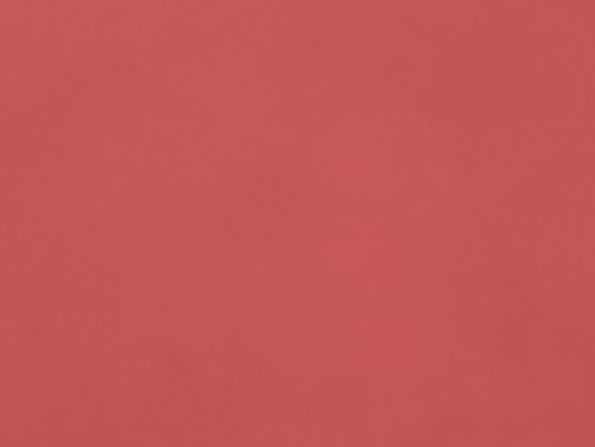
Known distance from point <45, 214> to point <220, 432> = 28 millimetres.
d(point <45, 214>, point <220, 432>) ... 28 millimetres.
